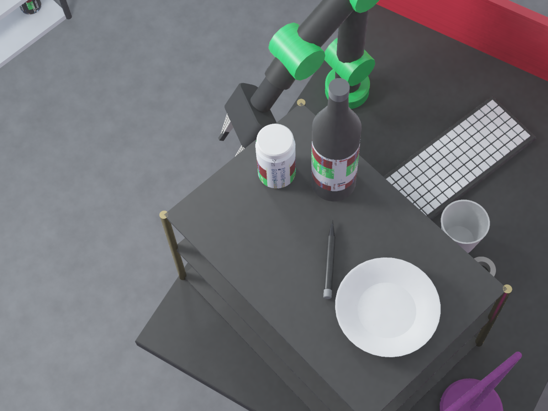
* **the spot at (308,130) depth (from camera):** 1.72 m
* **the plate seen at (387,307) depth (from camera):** 1.57 m
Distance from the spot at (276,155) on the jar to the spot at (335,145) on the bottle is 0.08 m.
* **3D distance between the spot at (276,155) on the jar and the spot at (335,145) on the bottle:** 0.08 m
